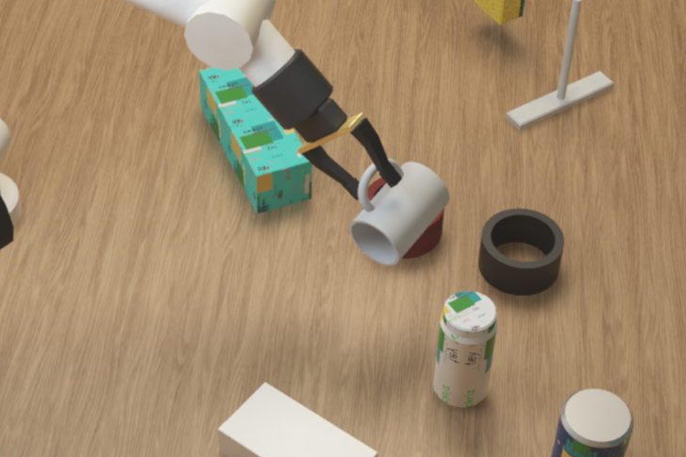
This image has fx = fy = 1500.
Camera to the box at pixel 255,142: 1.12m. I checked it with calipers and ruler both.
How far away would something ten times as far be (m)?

That comes to 11.2m.

